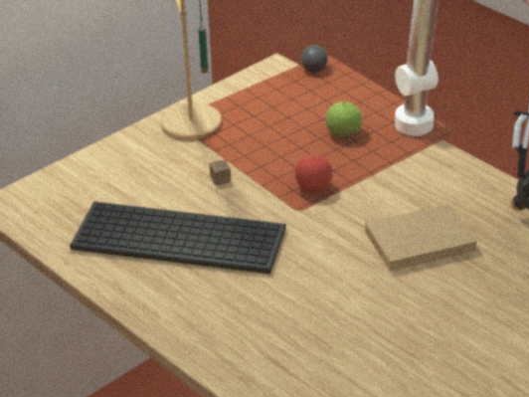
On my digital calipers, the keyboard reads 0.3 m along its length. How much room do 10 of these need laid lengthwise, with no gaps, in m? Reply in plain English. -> That would be 3 m.
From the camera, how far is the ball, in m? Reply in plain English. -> 2.29 m from the camera.
